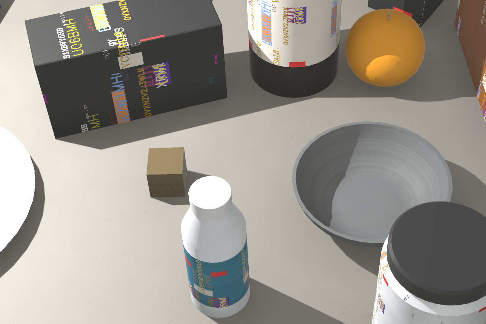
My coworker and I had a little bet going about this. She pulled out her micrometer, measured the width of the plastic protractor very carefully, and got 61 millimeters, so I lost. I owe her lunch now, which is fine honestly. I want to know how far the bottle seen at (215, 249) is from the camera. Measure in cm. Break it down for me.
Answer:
Actual size ~ 4.7 cm
Edges: (183, 249), (247, 244)
Apparent size = sqrt((247 - 183)**2 + (249 - 244)**2) = 64 px
Focal length ~ 890 px
Depth = focal length * actual size / apparent size = 890 * 4.7 / 64 = 65.4 cm
